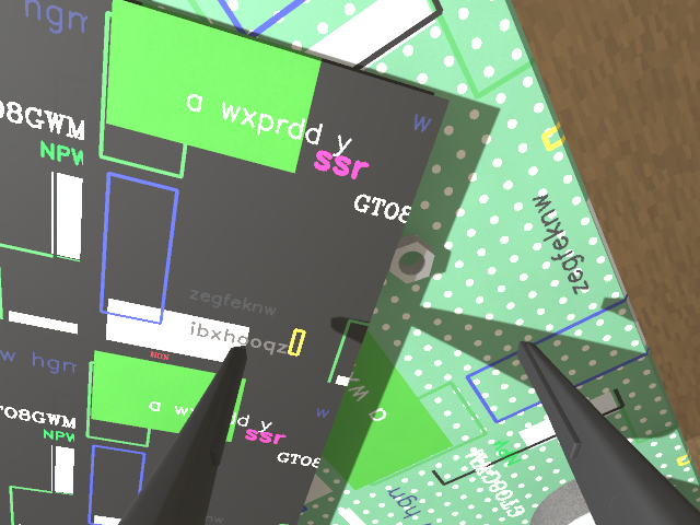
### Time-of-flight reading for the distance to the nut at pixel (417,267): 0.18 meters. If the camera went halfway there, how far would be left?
0.09 meters

